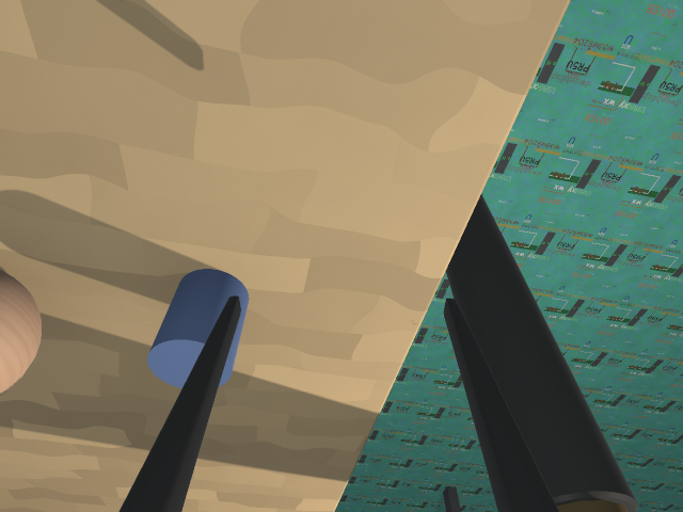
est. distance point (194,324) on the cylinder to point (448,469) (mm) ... 2492
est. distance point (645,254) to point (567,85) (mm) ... 678
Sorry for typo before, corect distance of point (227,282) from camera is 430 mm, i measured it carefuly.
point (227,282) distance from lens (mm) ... 430
